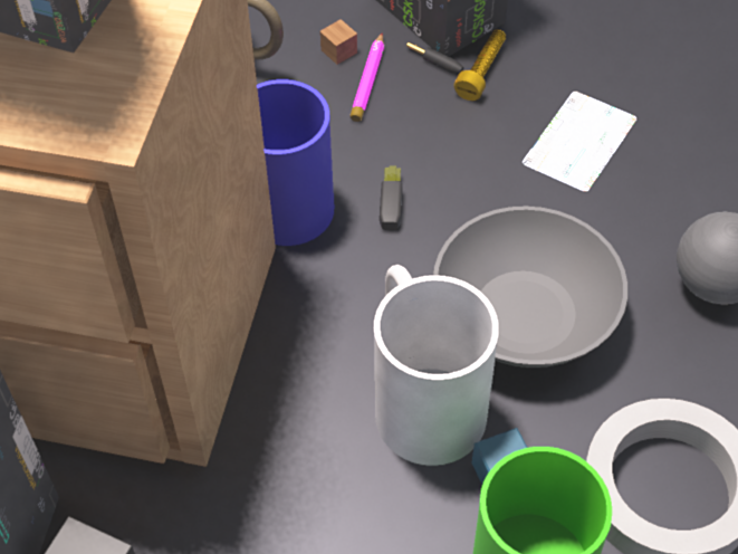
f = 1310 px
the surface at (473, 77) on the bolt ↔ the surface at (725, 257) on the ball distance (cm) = 25.1
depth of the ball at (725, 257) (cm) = 86.4
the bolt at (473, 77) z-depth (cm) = 100.7
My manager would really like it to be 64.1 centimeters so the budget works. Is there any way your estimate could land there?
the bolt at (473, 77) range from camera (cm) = 100.7
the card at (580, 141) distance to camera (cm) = 99.7
